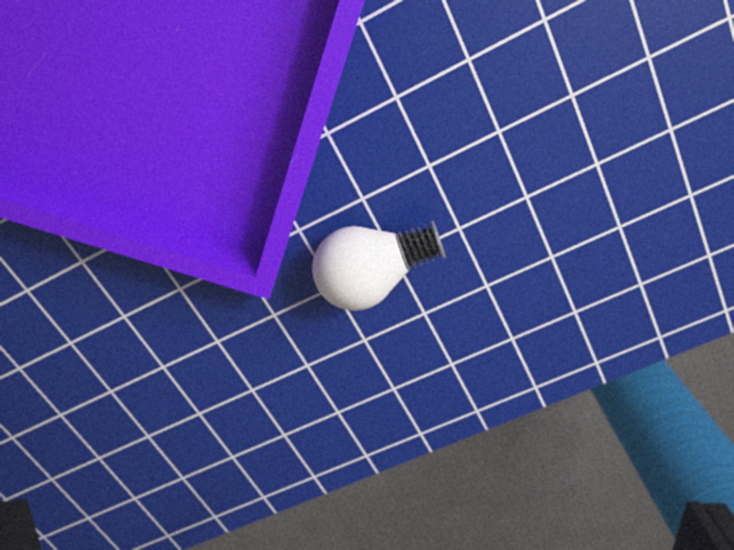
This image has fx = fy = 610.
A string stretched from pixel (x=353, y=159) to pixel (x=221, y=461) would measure 0.148 metres.
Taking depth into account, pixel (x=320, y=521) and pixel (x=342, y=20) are 1.091 metres apart.
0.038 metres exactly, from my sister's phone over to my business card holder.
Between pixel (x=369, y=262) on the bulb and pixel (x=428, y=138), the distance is 0.049 metres.
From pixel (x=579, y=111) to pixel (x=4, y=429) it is 0.265 metres.
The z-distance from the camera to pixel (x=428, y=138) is 0.212 metres.
